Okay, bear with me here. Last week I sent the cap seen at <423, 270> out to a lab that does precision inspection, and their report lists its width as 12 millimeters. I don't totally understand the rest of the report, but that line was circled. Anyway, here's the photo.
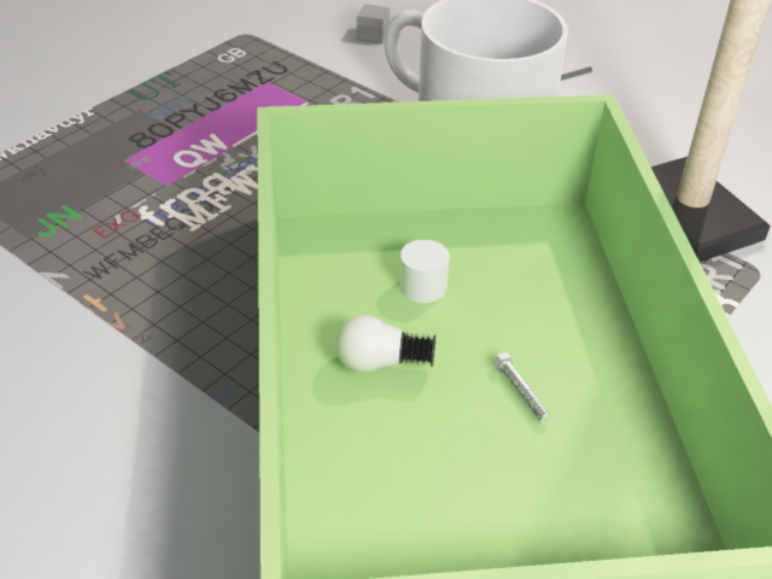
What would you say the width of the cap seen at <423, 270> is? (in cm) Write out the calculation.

True size ~ 1.2 cm (given)
Answer: 1.2 cm
